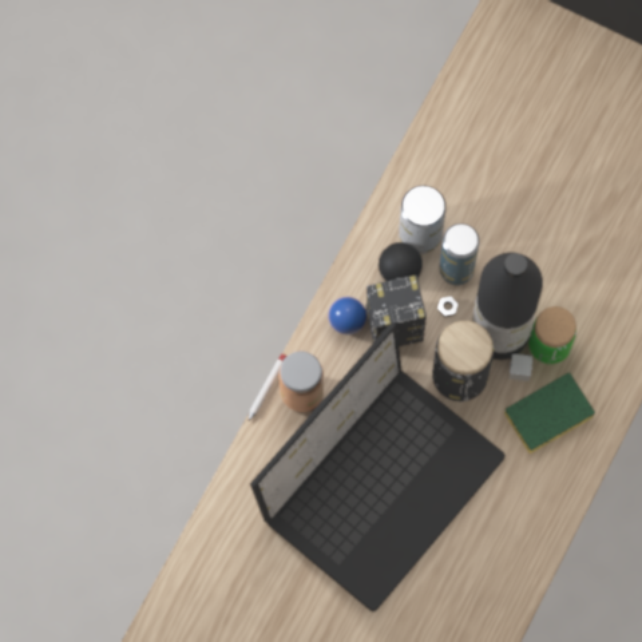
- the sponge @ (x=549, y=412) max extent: 11cm
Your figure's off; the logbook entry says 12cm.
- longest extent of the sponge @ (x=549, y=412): 12cm
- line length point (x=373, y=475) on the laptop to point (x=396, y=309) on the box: 26cm
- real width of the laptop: 32cm
